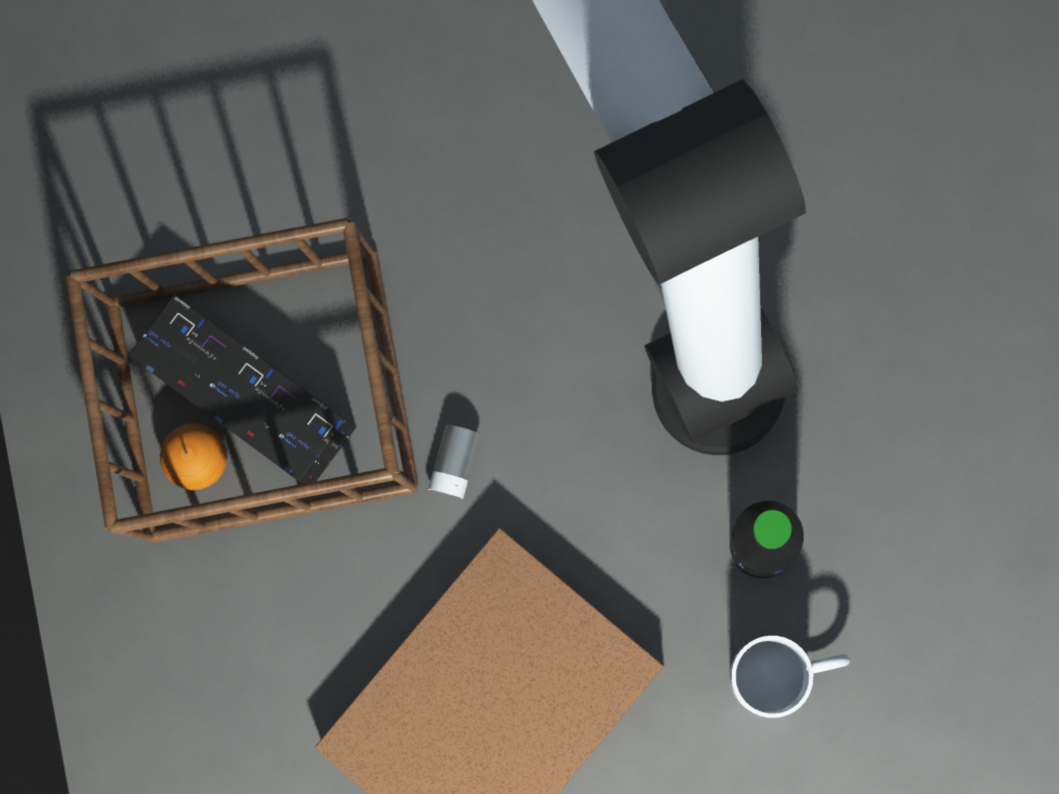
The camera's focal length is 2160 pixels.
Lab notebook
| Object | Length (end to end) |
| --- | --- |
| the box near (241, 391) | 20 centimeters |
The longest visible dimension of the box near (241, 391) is 20 centimeters.
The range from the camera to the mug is 193 centimeters.
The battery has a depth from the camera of 193 centimeters.
